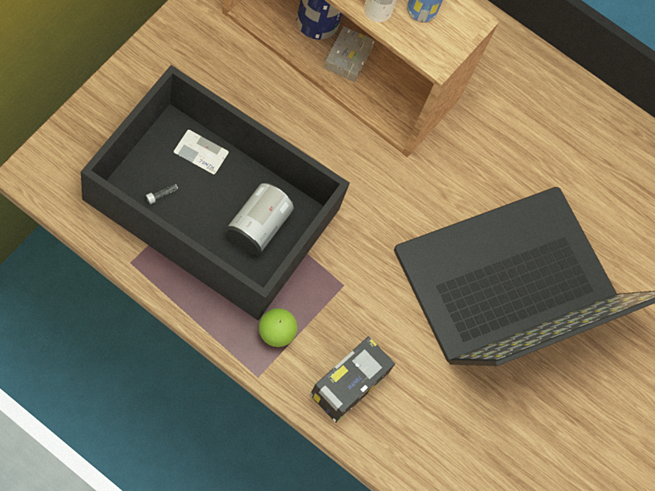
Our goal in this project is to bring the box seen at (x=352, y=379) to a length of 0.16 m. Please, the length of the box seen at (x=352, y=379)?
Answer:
about 0.14 m
